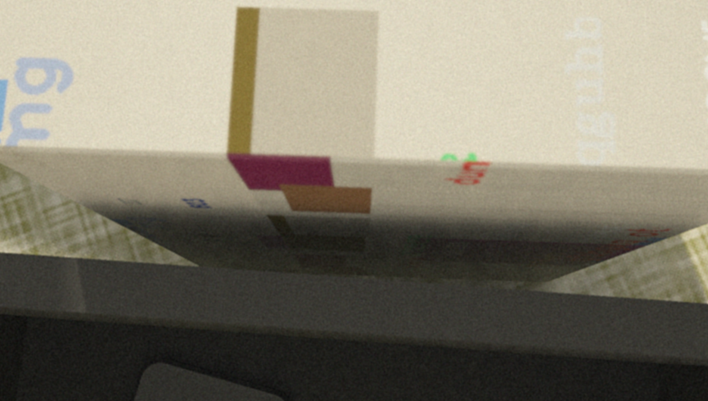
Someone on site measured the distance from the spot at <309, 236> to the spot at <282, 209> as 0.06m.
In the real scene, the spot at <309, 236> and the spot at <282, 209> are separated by 0.06m, point to point.
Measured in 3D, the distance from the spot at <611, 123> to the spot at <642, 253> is 0.304m.
